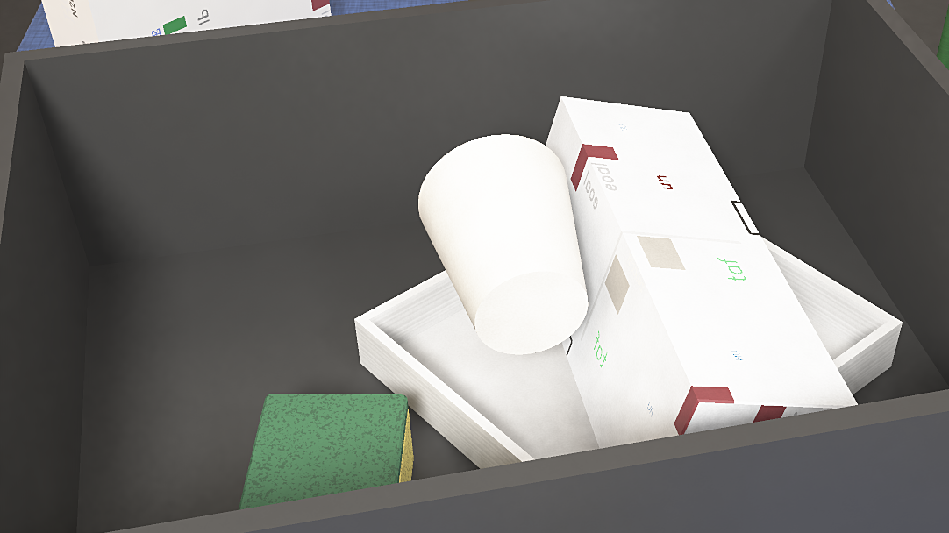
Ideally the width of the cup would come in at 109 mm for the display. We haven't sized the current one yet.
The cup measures 58 mm across.
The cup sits 509 mm from the camera.
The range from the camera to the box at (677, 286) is 494 mm.
